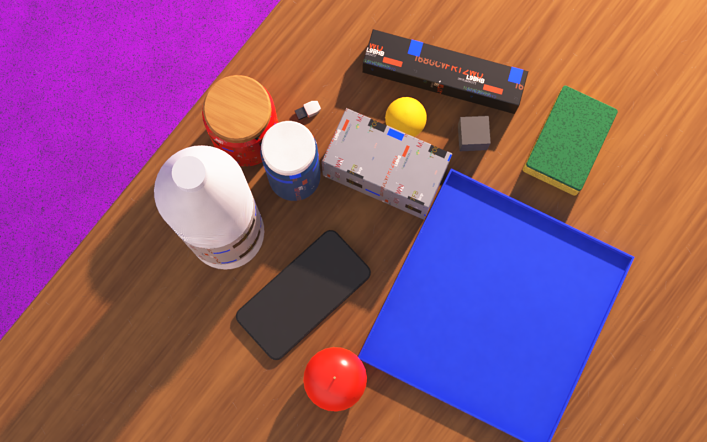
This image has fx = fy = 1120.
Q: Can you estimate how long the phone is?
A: Somewhere around 0.15 meters.
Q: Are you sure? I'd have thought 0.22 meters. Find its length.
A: 0.15 meters end to end.
